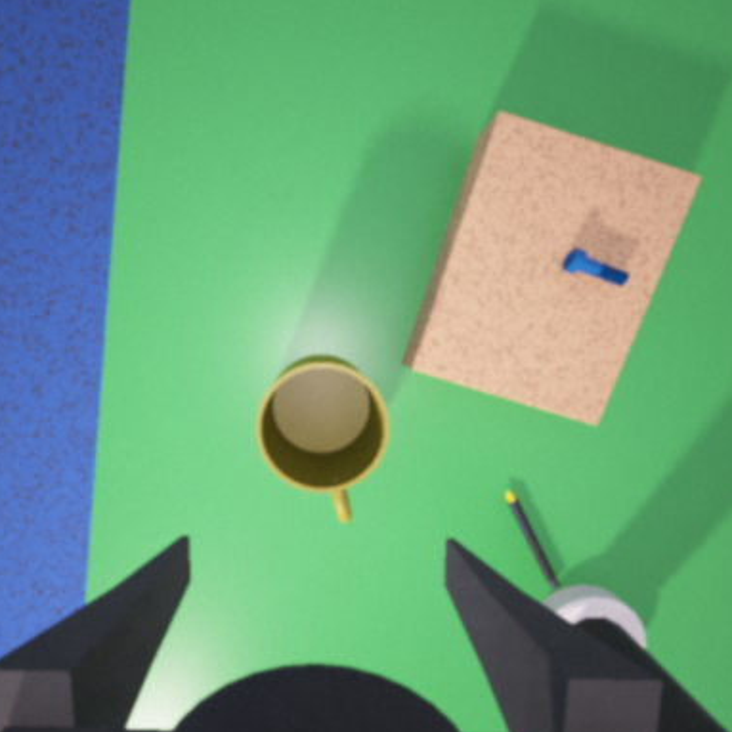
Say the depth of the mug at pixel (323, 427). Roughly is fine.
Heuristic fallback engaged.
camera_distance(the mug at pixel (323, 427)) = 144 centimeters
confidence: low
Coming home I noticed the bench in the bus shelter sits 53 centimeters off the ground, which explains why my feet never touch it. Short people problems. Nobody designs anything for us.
Seen from the camera, the mug at pixel (323, 427) lies at a depth of 34 centimeters.
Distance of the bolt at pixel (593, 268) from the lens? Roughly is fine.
Relative to the camera, the bolt at pixel (593, 268) sits at a depth of 30 centimeters.
